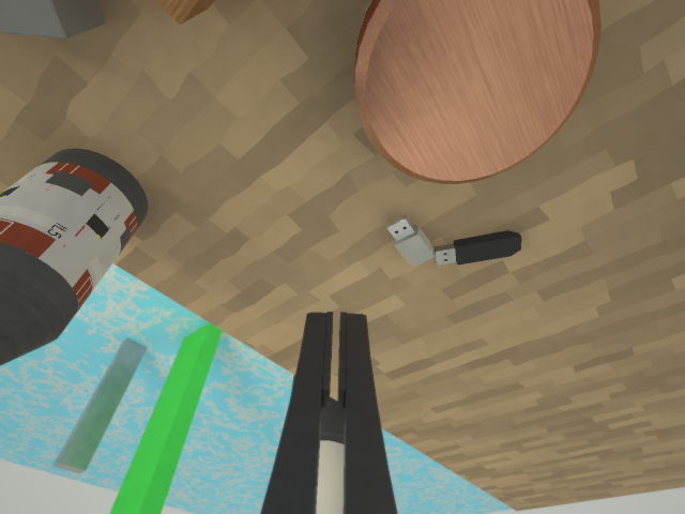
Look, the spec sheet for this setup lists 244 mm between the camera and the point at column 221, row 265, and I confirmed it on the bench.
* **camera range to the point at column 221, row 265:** 244 mm
